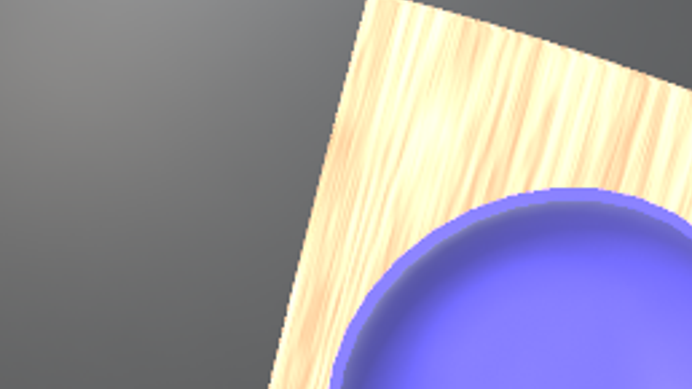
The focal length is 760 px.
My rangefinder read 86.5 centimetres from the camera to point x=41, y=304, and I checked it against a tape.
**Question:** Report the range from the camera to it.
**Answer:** 86.5 centimetres

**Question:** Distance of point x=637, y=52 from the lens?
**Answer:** 79.8 centimetres

